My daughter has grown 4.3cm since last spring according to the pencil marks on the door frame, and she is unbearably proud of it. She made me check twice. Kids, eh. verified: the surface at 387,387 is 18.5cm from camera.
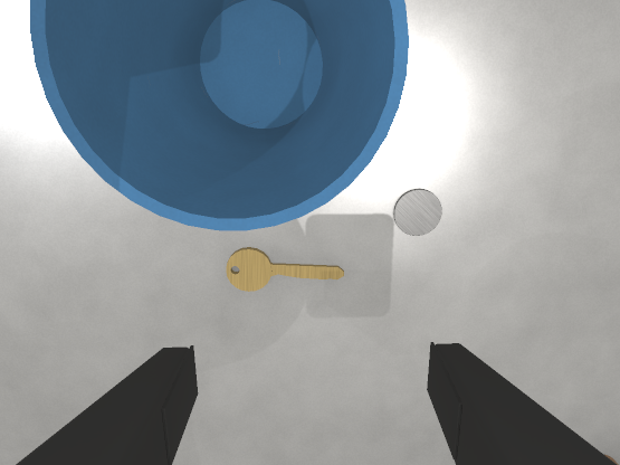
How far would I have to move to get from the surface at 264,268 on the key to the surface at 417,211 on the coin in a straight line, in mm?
It comes to 56 millimeters.
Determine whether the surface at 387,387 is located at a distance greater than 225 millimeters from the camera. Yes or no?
No
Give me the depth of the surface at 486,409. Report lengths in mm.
Depth: 76 millimeters.
